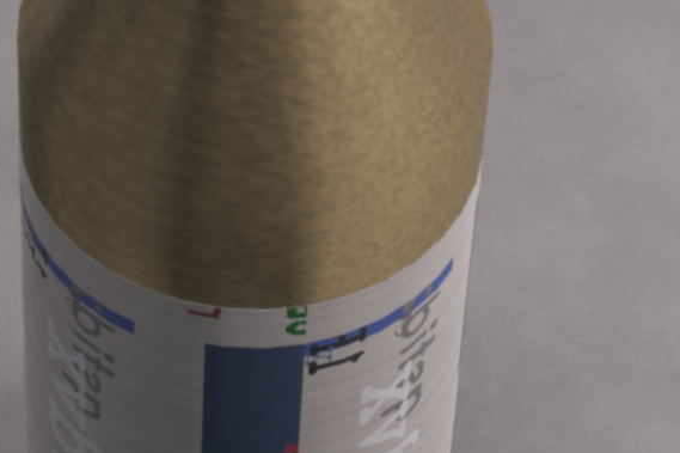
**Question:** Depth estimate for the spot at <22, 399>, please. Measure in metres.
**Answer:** Around 0.709 m.

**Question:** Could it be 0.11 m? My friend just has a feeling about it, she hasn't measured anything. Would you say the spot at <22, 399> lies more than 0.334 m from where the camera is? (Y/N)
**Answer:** Y.

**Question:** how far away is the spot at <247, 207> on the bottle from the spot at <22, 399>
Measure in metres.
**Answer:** Around 0.168 m.

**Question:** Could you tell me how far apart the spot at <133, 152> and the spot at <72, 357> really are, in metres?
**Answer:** Around 0.053 m.

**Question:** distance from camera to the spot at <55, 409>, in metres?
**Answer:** Around 0.609 m.

